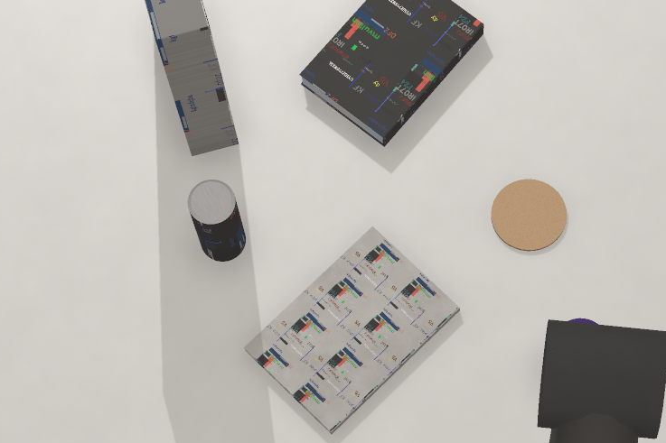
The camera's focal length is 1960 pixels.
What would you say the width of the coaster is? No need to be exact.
9 centimeters
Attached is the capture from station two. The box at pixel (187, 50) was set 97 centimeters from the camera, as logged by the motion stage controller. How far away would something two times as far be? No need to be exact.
194 centimeters
